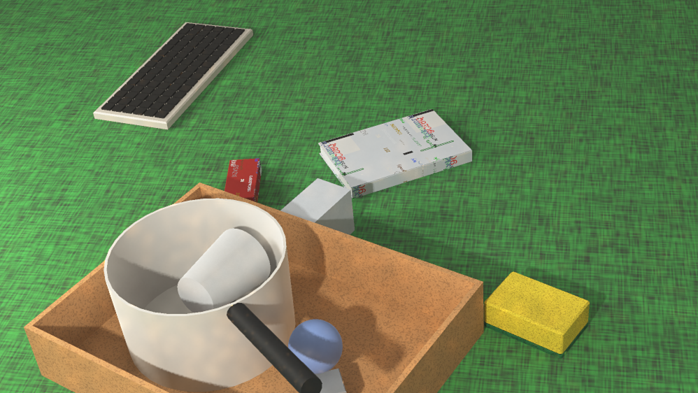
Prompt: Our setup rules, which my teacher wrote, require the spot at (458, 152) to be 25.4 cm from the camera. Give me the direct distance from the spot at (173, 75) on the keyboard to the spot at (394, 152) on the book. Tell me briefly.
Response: roughly 43.1 cm

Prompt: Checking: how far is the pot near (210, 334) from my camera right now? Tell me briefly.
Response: I'd estimate 107.9 cm.

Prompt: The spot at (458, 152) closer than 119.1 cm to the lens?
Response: nope

